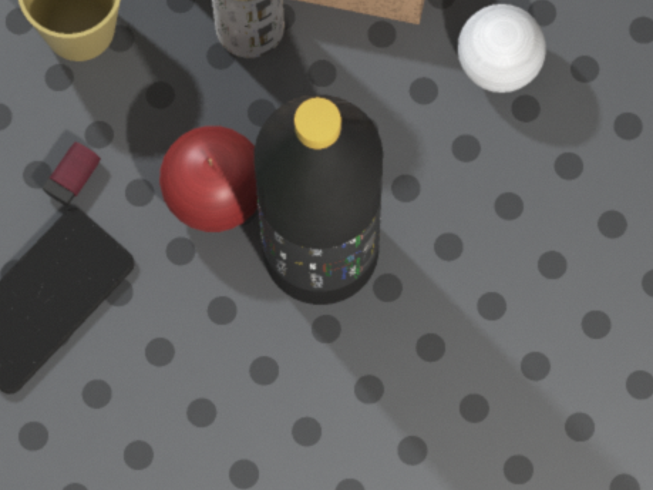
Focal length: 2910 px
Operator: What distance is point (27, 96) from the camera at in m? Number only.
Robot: 2.23
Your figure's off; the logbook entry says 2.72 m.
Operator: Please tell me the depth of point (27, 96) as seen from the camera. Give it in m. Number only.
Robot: 2.72
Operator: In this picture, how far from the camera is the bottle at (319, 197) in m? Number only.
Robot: 2.37
